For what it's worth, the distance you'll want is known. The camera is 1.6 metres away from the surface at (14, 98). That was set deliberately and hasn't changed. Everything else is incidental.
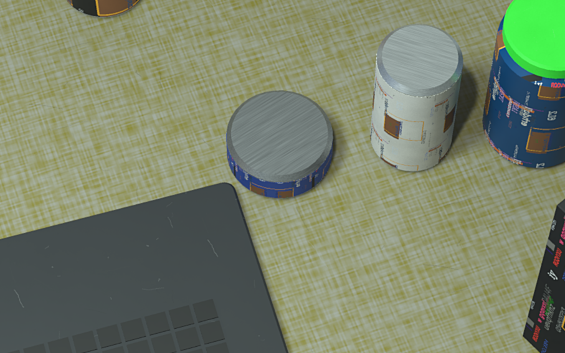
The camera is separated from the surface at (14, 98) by 1.6 metres.
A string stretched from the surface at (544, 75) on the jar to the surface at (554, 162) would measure 0.13 metres.
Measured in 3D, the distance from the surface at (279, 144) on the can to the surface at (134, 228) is 0.13 metres.
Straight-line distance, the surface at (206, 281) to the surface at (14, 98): 0.24 metres.
